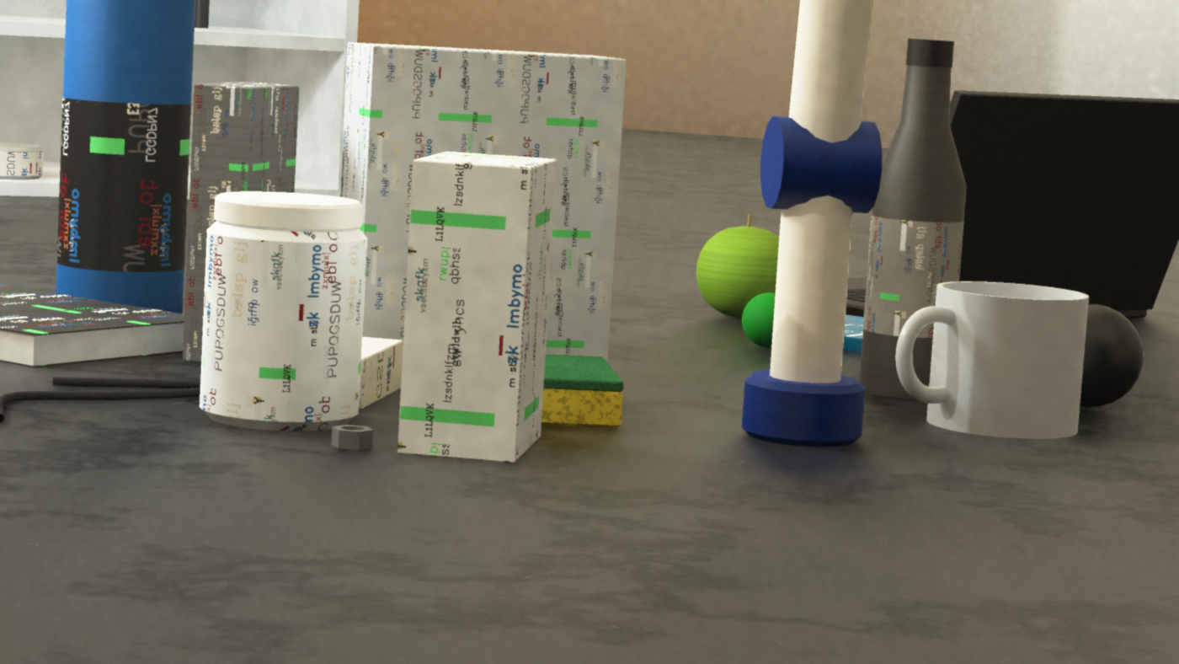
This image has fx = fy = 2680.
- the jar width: 0.09 meters
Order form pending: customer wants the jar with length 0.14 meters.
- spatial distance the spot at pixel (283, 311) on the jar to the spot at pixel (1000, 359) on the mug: 0.43 meters
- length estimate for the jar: 0.13 meters
